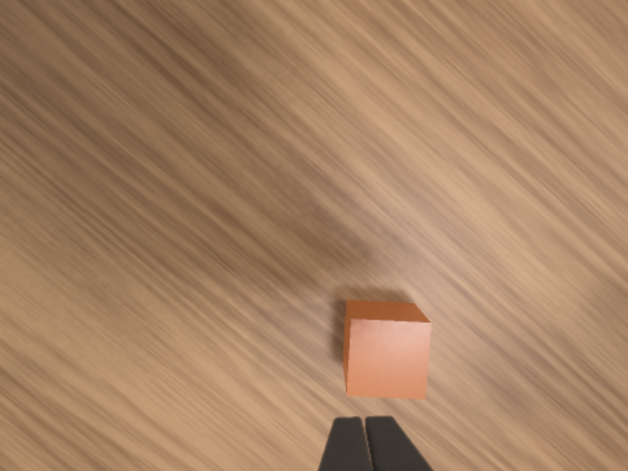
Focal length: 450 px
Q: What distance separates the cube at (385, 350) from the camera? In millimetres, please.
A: 155
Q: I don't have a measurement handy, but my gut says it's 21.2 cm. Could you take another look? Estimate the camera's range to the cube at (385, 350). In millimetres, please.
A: 155
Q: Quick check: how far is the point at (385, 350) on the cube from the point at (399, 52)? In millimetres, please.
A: 110
